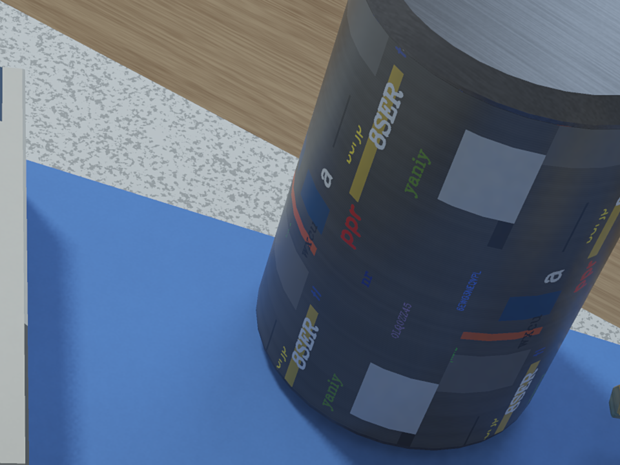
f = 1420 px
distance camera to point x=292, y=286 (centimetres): 33
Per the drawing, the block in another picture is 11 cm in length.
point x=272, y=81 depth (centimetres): 160
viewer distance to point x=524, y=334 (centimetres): 31
